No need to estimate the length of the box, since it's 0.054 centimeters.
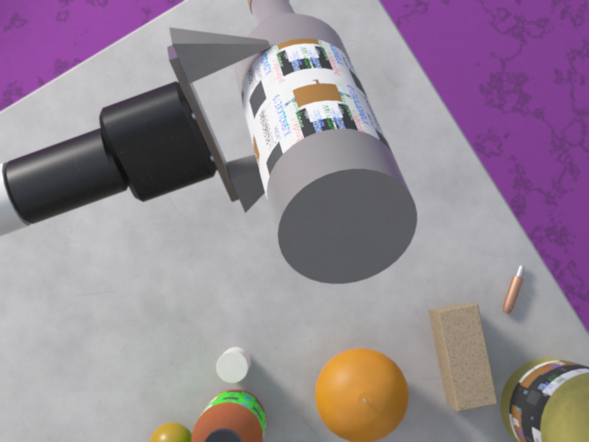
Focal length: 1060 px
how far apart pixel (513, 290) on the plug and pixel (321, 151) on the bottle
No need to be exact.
~44 centimeters
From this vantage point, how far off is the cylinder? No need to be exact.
~90 centimeters
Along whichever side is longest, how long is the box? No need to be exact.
It looks closer to 9 centimeters, so I'd double-check that 0.054 centimeters.
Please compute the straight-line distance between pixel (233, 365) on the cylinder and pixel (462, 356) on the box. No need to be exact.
~19 centimeters
